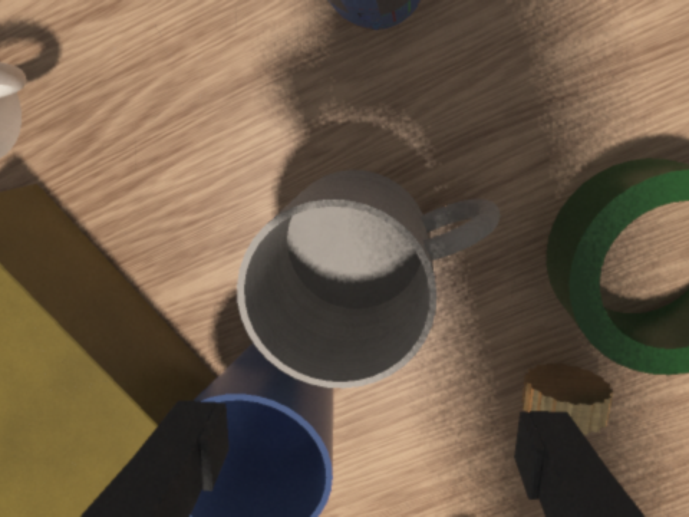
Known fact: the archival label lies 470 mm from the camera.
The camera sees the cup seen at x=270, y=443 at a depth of 325 mm.
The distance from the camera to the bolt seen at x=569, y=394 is 295 mm.
